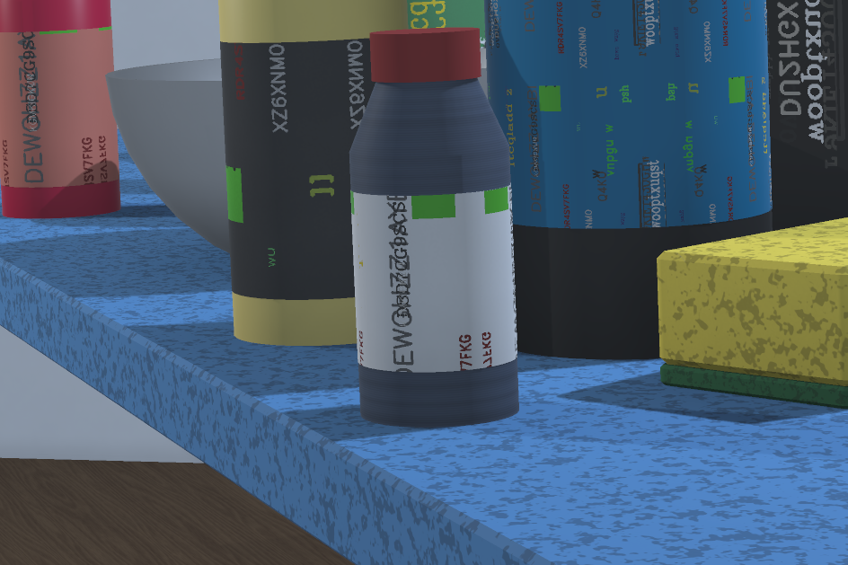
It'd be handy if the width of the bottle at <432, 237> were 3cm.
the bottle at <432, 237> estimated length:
11cm
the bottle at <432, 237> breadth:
4cm
